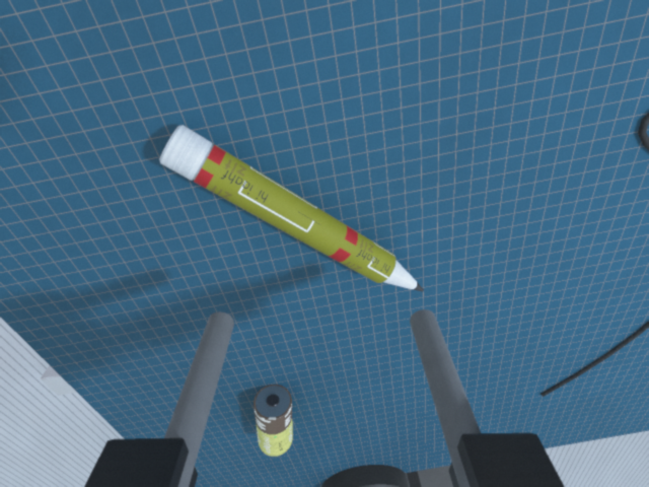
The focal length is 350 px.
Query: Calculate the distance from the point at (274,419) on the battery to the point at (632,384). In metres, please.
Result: Around 0.297 m.
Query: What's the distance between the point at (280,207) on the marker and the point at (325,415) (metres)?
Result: Around 0.2 m.
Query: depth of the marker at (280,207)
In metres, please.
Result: Around 0.153 m.
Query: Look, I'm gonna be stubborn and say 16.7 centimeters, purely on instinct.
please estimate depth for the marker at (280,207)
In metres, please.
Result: Around 0.153 m.
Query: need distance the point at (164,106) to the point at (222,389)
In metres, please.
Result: Around 0.192 m.
